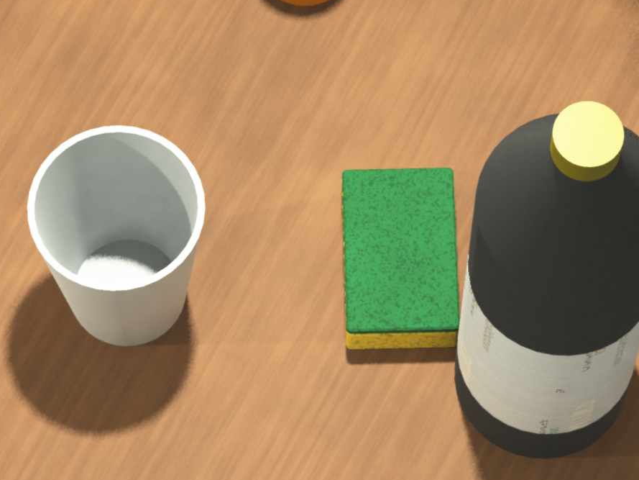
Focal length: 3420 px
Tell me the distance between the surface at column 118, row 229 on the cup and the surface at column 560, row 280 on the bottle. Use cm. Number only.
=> 33
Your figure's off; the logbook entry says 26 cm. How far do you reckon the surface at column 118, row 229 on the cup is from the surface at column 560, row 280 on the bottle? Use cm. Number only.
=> 26
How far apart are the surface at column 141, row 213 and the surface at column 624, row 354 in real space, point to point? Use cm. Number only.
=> 22
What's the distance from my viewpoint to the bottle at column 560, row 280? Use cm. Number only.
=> 119
